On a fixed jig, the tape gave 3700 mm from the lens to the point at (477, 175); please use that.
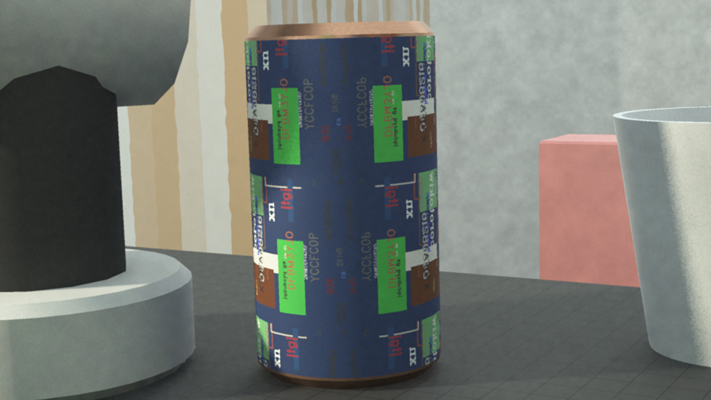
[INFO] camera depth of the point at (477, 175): 3700 mm
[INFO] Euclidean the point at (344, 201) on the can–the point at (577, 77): 3360 mm
